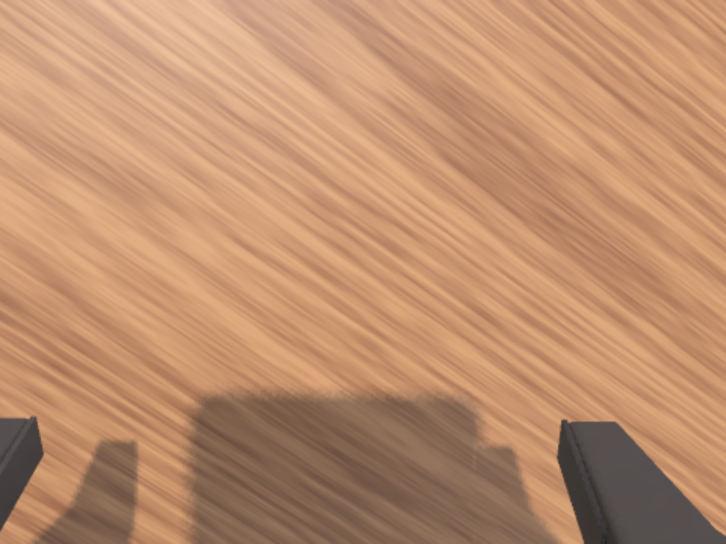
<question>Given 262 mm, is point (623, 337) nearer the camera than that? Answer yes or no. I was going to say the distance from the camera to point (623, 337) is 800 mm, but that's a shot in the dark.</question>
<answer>yes</answer>
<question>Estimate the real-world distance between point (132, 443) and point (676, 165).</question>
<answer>approx. 133 mm</answer>
